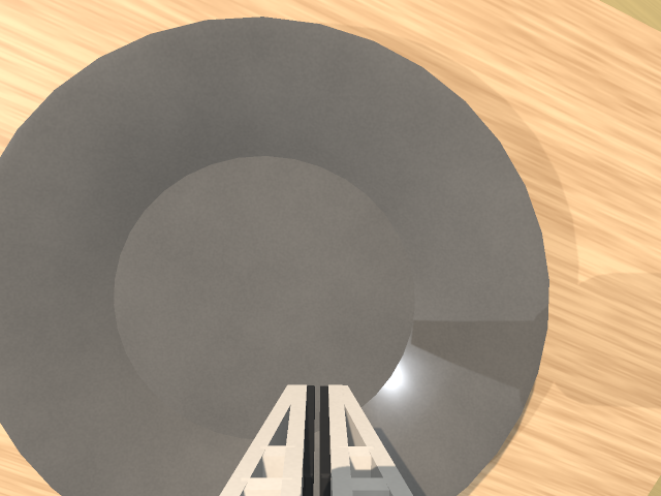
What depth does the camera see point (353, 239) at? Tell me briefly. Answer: Point (353, 239) has a depth from the camera of 166 millimetres.
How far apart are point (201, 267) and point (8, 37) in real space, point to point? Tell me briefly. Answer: The distance from point (201, 267) to point (8, 37) is 74 millimetres.
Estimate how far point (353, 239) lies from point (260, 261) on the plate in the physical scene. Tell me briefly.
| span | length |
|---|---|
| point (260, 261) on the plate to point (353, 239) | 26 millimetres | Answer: Point (260, 261) on the plate and point (353, 239) are 26 millimetres apart.
